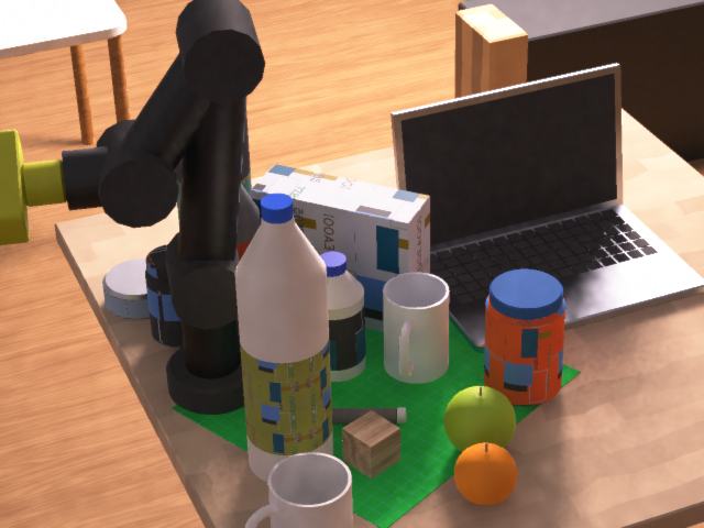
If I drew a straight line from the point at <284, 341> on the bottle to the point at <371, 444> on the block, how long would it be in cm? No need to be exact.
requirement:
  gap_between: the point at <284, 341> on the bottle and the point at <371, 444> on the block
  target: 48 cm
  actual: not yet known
Measured in 3D, the distance from the point at <284, 341> on the bottle to the point at <371, 444> on the block is 16 cm.
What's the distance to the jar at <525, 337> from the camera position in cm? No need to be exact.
Measured from the camera, the jar at <525, 337> is 176 cm away.
